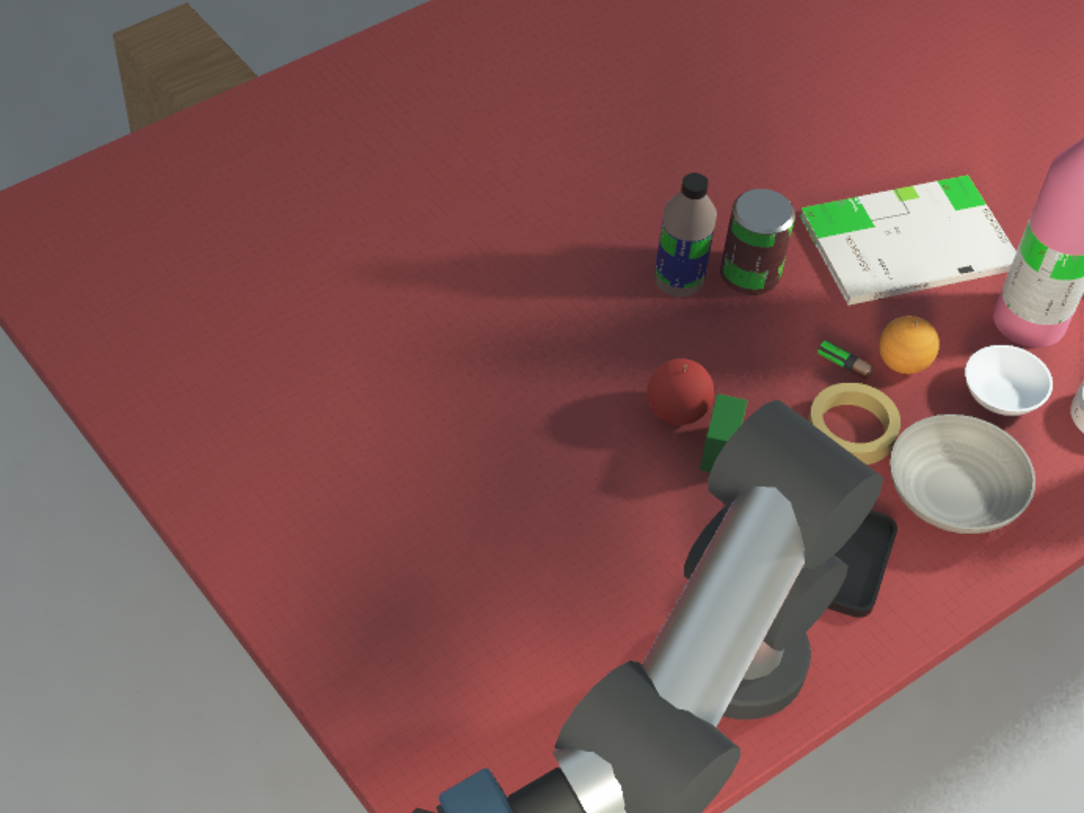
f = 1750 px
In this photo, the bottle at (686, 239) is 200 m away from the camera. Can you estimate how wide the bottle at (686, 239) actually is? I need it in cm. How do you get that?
200 m can't be right, so I'll go by the picture.
Distance from the camera ≈ 205.0 cm
Edges: (660, 230), (711, 238)
Span in the image = √((711 − 660)² + (238 − 230)²) = 52 px
Physical span = distance from the camera × span in the image ÷ focal length = 205.0 × 52 ÷ 1750 = 6.1 cm
